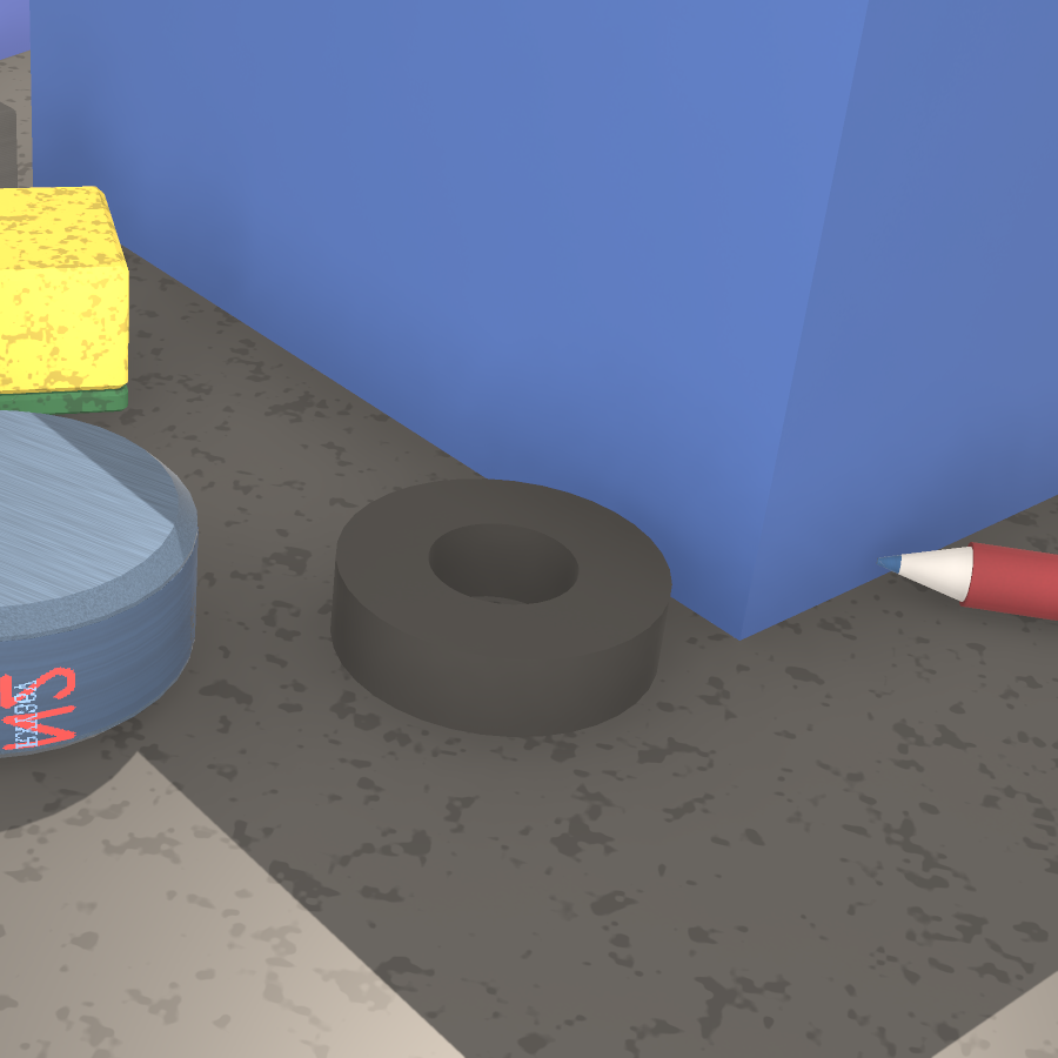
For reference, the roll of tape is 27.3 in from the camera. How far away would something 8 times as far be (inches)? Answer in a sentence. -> That would be 218.4 in.
